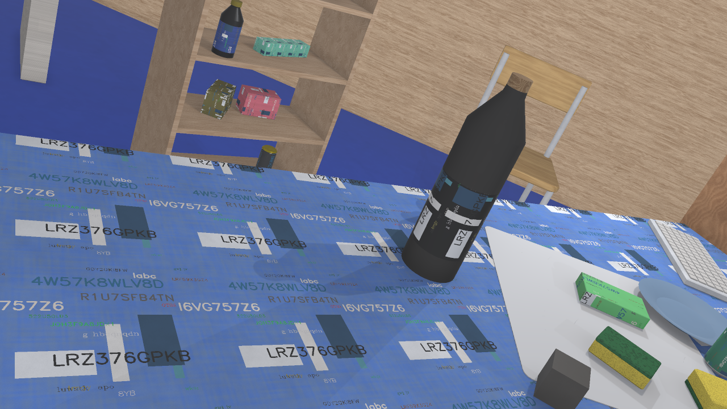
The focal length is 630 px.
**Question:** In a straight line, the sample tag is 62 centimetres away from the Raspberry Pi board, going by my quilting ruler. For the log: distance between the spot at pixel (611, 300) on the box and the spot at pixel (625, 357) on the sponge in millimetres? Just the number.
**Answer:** 169

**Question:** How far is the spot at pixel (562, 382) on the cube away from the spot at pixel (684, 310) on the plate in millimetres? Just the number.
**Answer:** 541

